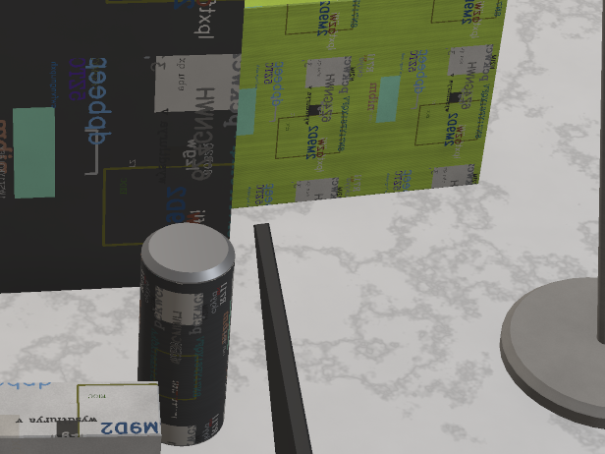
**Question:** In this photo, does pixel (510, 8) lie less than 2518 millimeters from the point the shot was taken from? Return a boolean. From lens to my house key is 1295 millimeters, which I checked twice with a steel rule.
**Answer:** True

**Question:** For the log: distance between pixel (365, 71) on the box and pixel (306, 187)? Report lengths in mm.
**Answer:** 99 millimeters

